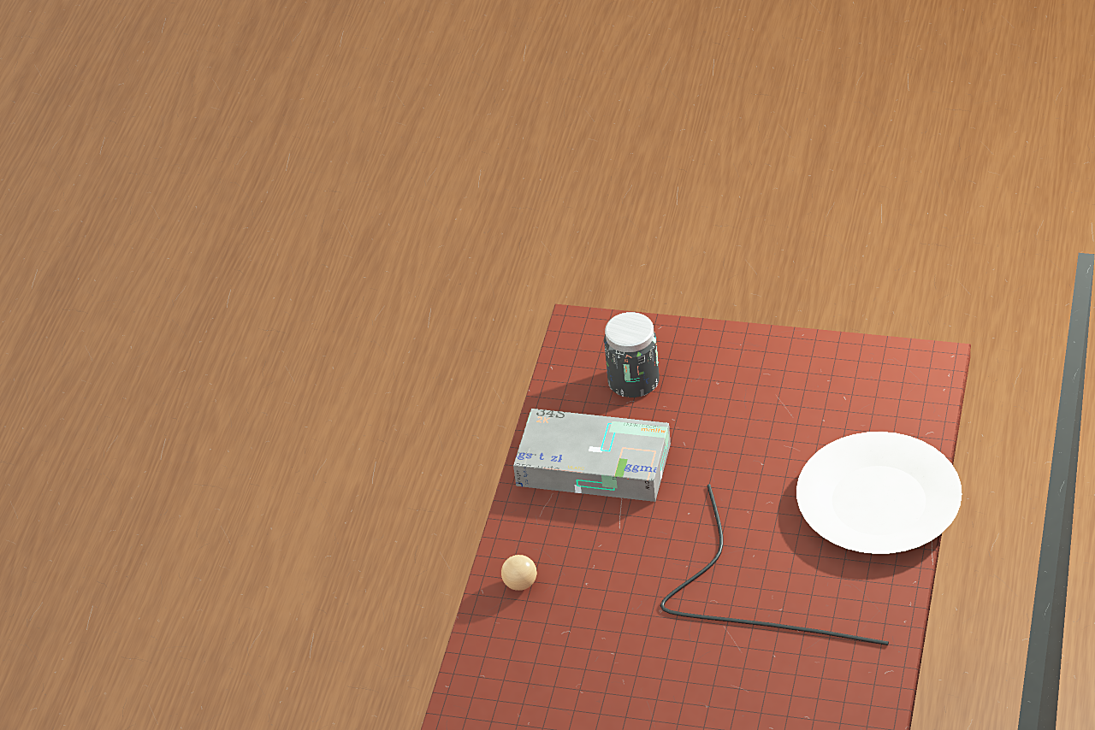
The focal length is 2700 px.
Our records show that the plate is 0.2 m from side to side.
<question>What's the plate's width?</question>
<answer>0.2 m</answer>
